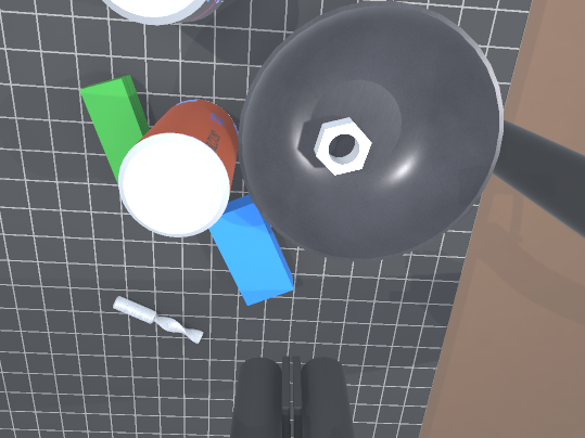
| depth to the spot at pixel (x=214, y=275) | 43.9 cm. |
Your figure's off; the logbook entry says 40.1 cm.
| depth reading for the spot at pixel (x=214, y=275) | 40.1 cm. |
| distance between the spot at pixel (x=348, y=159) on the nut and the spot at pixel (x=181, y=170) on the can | 14.5 cm. |
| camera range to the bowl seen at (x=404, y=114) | 35 cm. |
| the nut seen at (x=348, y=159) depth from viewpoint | 35 cm. |
